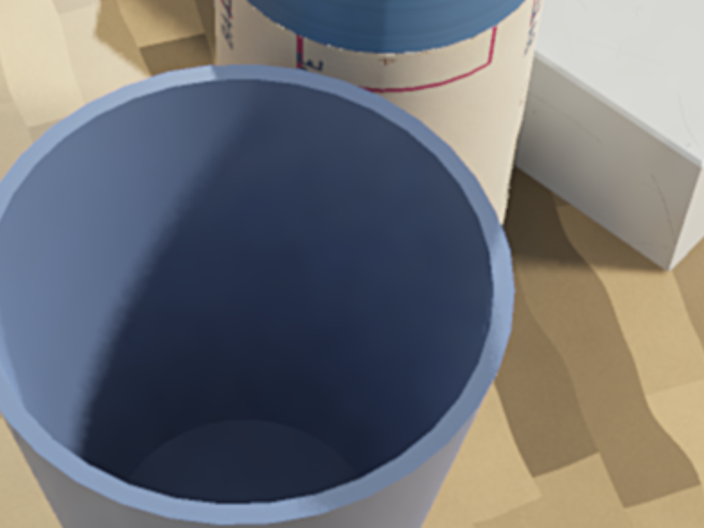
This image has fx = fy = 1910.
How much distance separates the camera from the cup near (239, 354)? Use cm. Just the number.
36.2

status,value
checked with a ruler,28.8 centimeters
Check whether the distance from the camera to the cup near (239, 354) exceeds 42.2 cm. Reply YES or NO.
NO.

